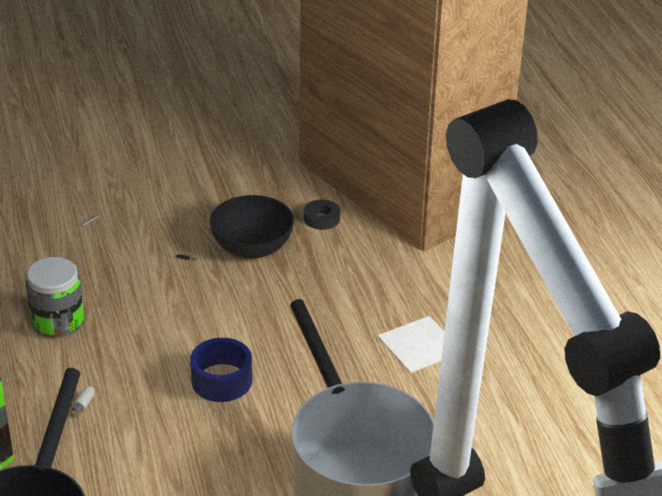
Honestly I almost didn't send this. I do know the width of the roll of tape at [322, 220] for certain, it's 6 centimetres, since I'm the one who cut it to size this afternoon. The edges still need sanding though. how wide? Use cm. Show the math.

Physical size = 6.0 cm (given)
No estimate is needed, so the answer is 6.0 cm.
